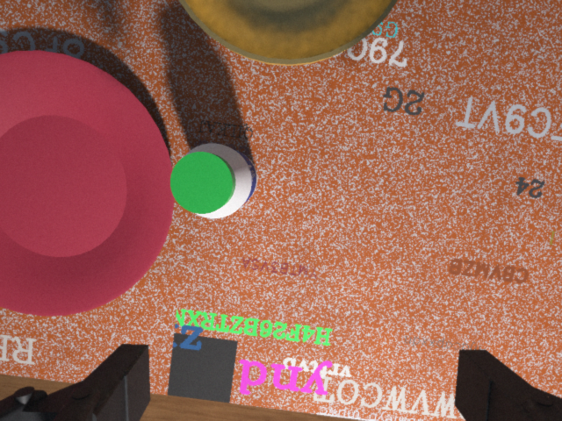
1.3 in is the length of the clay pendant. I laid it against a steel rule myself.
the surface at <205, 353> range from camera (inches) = 11.3
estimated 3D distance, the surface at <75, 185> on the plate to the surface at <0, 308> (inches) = 4.6
